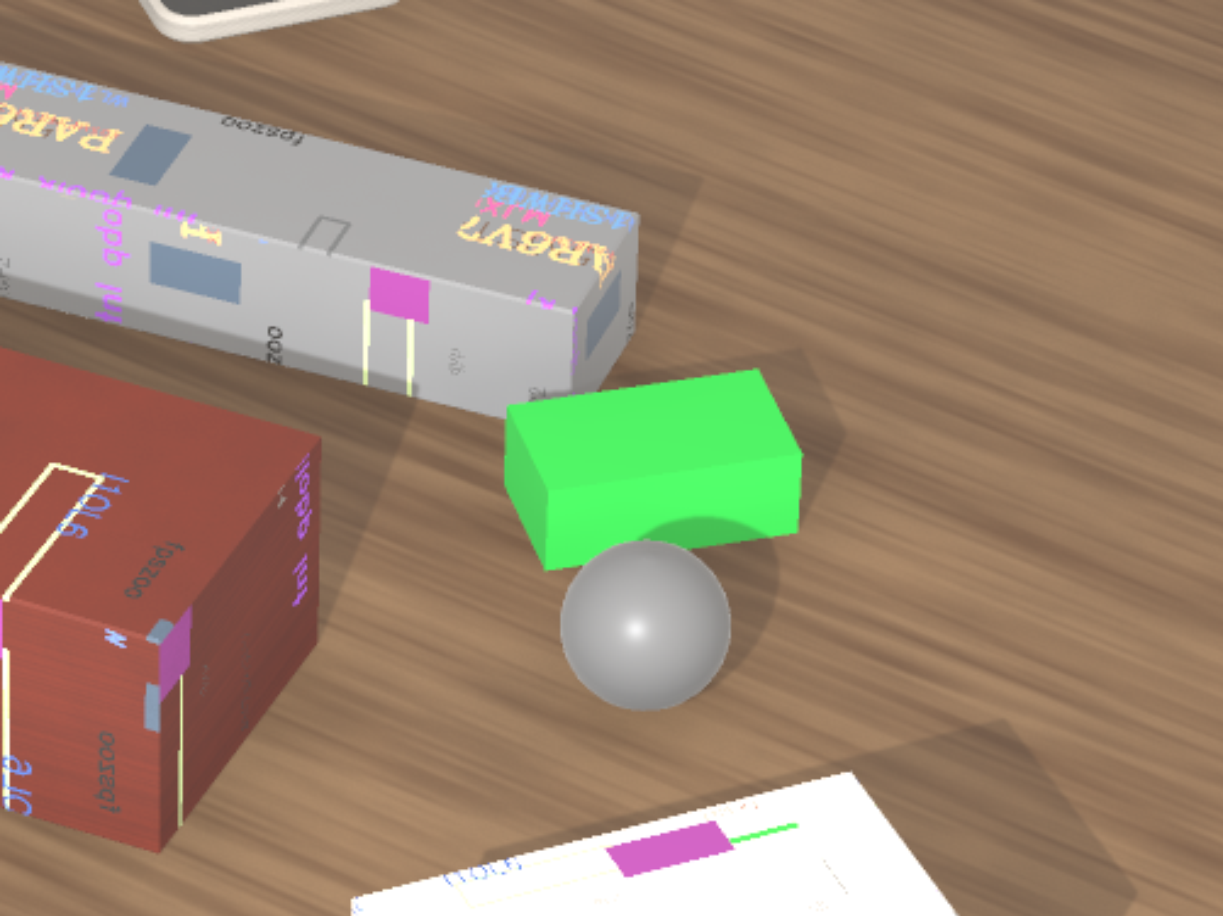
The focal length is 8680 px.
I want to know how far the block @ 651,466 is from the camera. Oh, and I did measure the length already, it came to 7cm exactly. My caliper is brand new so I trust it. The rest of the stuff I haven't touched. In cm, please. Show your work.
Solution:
True size ≈ 7.0 cm (as stated)
Edge pixels: (508, 490), (797, 448)
Size in pixels = √((797 − 508)² + (490 − 448)²) = 292 px
Distance = focal length × true size / size in pixels = 8680 × 7.0 / 292 = 208.1 cm
